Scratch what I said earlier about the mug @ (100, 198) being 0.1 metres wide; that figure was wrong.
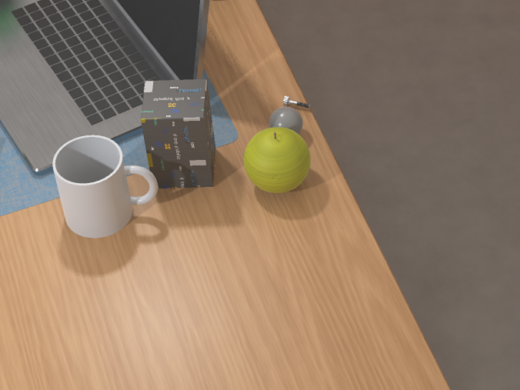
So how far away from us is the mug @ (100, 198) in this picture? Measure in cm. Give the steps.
Real size ≈ 11.9 cm
Edge pixels: (59, 149), (129, 219)
Size in pixels = √((129 − 59)² + (219 − 149)²) = 99 px
Focal length ≈ 1530 px
Distance from the camera = focal length × real size / size in pixels = 1530 × 11.9 / 99 = 183.9 cm
